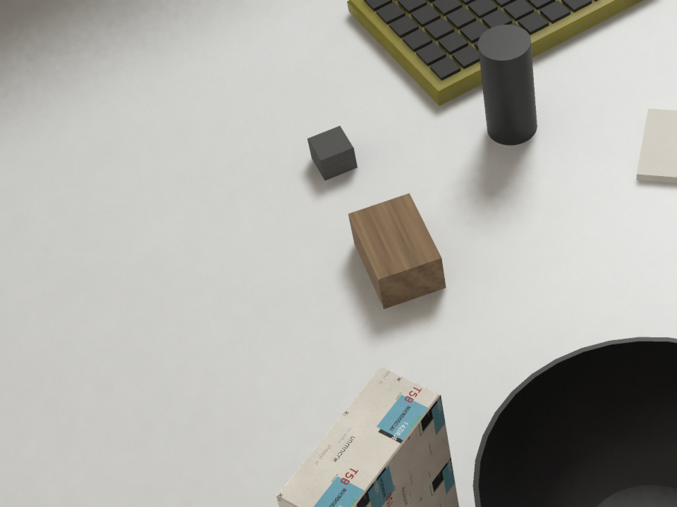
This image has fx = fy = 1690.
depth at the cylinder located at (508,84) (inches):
45
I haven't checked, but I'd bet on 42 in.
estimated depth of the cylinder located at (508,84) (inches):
45
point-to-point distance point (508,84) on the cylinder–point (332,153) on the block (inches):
5
